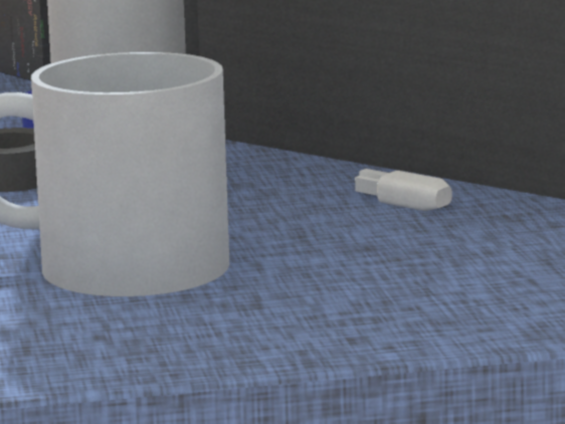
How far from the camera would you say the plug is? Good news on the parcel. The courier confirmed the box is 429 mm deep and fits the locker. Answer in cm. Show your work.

True span ≈ 1.6 cm
Opposite edges: (400, 205), (406, 171)
Span in the image = sqrt((406 - 400)^2 + (205 - 171)^2) = 35 px
Focal length ≈ 2170 px
Distance from the camera = focal length * true span / span in the image = 2170 * 1.6 / 35 = 99.2 cm
